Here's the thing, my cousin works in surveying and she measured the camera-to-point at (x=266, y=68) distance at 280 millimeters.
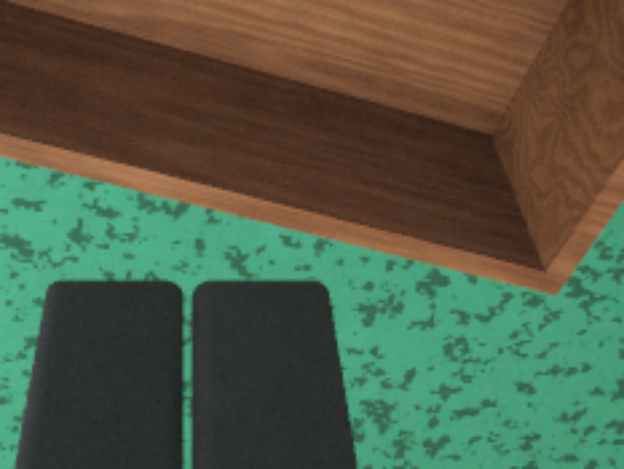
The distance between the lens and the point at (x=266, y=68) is 280 millimeters.
